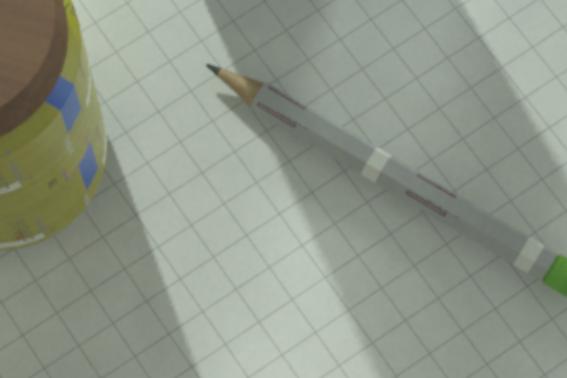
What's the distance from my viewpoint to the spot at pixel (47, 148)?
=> 0.399 m
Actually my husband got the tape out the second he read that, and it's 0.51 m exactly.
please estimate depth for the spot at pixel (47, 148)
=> 0.51 m
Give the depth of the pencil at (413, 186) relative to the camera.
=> 0.598 m
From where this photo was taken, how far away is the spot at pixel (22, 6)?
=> 0.48 m
